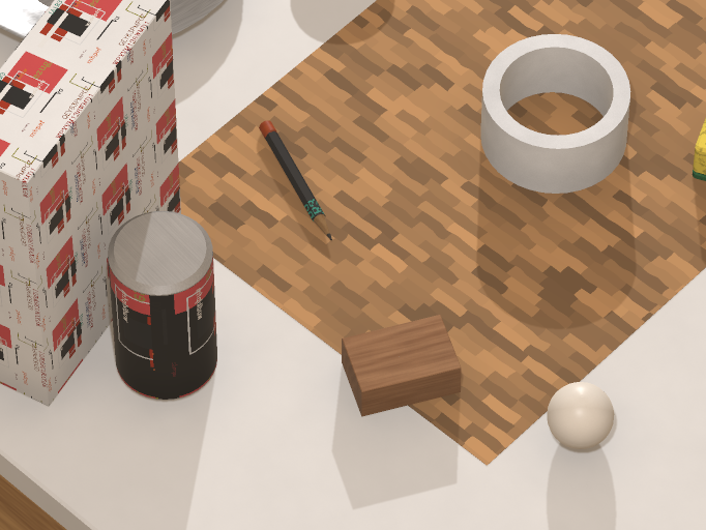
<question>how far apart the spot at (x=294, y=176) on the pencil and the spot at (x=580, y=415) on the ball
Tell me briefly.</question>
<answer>My estimate is 0.28 m.</answer>
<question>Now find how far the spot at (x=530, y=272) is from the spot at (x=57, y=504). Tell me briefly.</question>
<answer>Straight line: 0.35 m.</answer>
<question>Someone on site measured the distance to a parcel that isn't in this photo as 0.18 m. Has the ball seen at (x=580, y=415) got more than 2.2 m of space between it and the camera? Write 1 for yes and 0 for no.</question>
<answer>1</answer>
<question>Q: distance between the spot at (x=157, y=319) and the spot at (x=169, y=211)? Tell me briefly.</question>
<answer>They're about 0.07 m apart.</answer>
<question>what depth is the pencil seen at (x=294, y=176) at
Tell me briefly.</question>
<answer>2.83 m or so.</answer>
